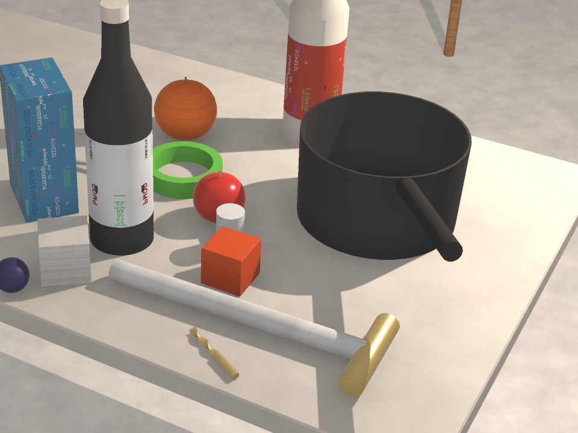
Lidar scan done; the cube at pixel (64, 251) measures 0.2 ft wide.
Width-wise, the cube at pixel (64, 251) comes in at 0.2 ft.
